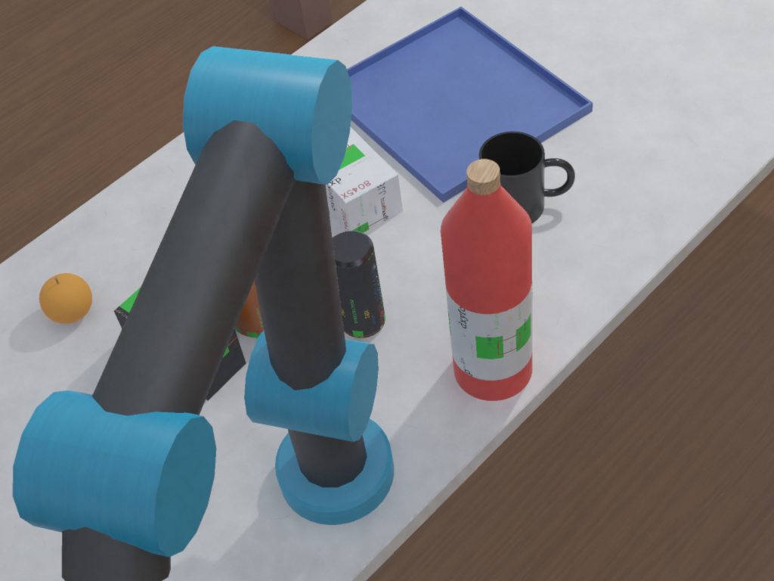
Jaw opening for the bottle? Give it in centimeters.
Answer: 8.5 cm
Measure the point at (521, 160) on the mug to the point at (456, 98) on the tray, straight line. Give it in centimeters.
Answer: Approximately 19 cm.
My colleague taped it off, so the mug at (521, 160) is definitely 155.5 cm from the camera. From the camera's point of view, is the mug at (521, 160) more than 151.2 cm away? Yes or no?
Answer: yes
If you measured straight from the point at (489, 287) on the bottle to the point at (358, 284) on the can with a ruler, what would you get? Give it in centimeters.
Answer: 21.3 cm
